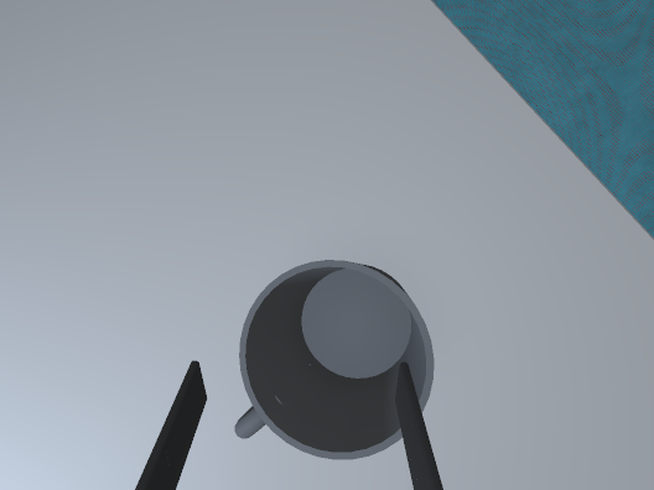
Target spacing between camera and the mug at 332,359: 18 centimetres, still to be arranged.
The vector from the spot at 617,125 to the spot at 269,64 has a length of 123.5 centimetres.
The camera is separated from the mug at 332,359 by 25.1 centimetres.
